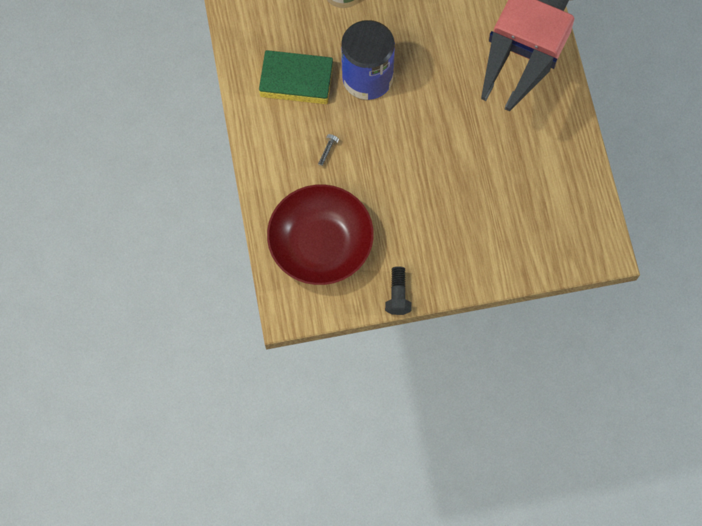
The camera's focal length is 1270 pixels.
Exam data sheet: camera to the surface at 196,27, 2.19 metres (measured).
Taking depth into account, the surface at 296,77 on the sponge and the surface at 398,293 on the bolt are 0.28 metres apart.
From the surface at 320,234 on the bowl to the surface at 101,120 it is 0.86 metres.
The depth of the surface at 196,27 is 2.19 metres.
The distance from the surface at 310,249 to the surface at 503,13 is 0.33 metres.
